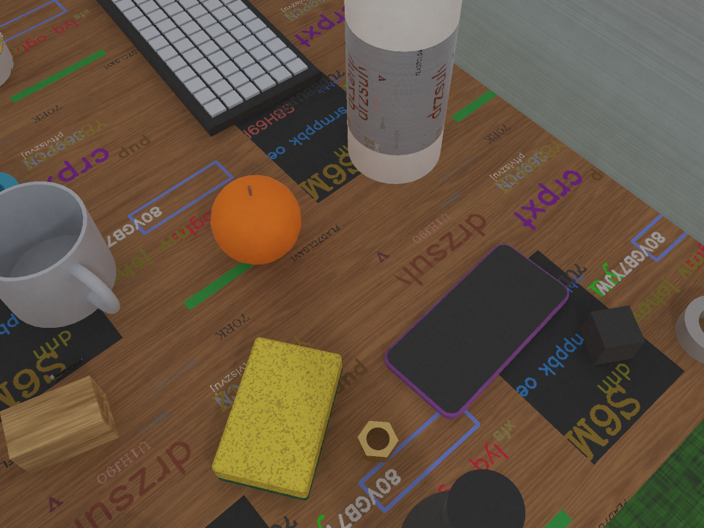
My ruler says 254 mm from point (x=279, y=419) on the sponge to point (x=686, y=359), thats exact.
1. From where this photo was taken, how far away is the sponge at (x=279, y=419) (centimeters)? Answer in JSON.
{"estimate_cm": 39.8}
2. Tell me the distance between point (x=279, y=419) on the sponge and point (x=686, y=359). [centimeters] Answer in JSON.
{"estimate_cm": 25.4}
